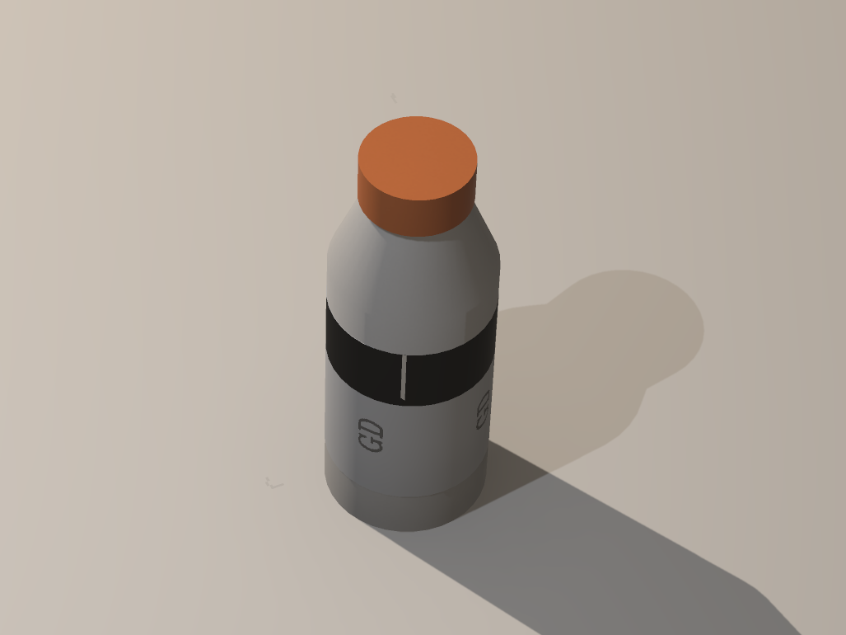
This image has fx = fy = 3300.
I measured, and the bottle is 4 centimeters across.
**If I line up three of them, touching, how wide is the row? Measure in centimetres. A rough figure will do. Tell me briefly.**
Going by the figure you gave, it's 12 centimeters.

